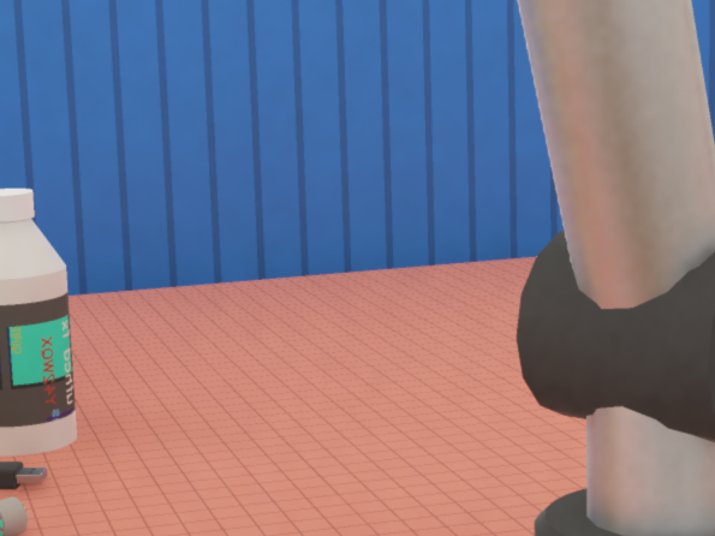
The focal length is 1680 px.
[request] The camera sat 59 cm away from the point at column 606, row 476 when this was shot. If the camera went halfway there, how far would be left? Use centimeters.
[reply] 29.5 centimeters
